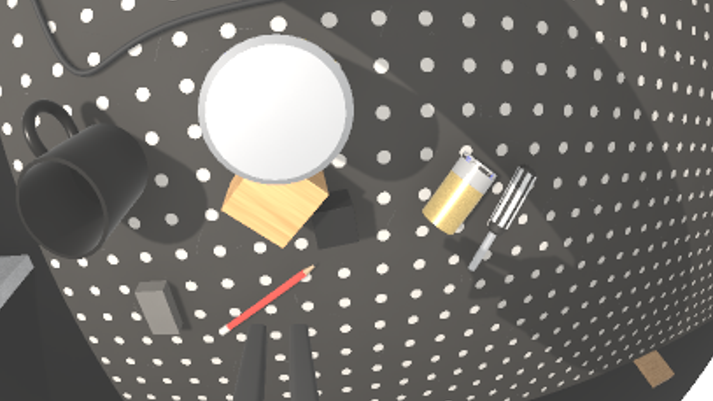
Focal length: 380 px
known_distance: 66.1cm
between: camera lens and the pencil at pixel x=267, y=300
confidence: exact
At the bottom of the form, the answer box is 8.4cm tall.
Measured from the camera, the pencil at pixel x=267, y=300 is 66.1cm away.
